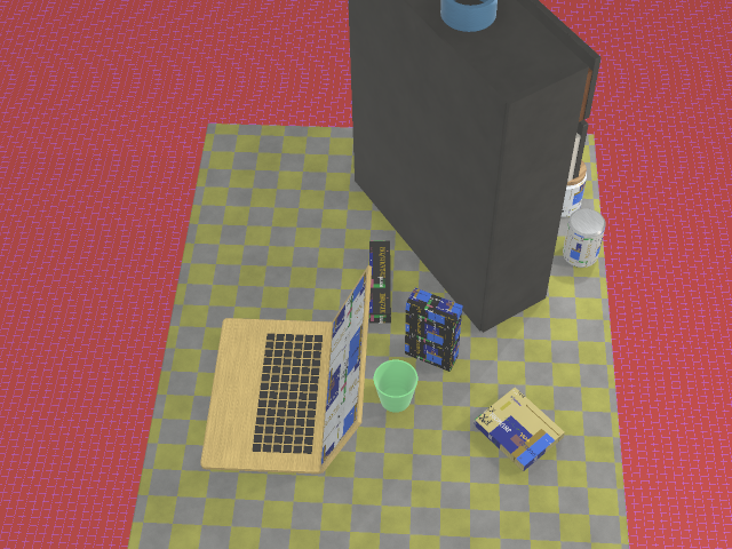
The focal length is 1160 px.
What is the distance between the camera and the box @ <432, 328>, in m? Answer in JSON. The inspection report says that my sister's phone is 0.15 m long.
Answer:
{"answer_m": 2.17}
